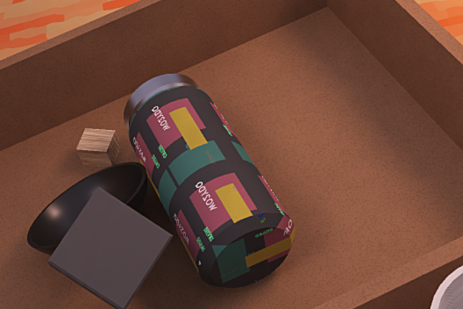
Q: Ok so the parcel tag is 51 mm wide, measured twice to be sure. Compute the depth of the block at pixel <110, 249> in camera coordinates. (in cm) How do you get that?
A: True size ≈ 4.9 cm
Edges: (72, 225), (147, 274)
Size in the image = √((147 − 72)² + (274 − 225)²) = 90 px
Focal length ≈ 780 px
Depth = focal length × true size ÷ size in the image = 780 × 4.9 ÷ 90 = 42.5 cm
